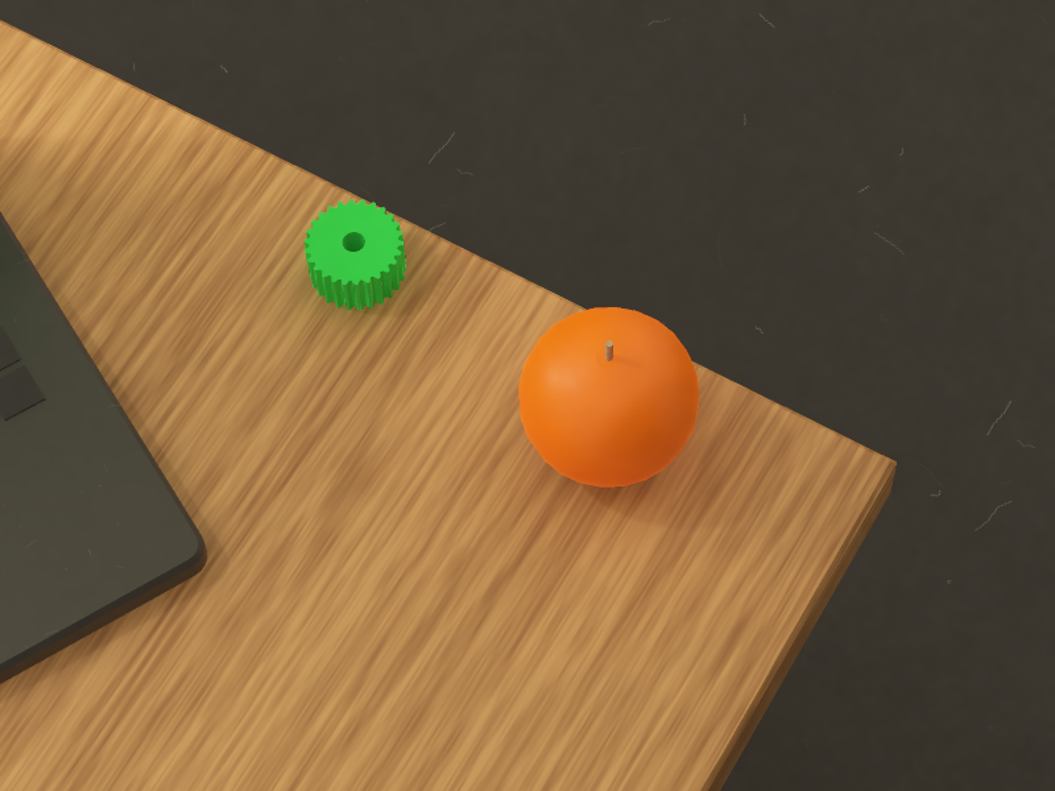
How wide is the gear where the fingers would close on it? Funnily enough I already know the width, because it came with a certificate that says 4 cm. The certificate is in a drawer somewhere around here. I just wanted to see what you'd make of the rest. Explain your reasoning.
Real size = 4.0 cm (given)
There's nothing to calculate: the width is 4.0 cm.
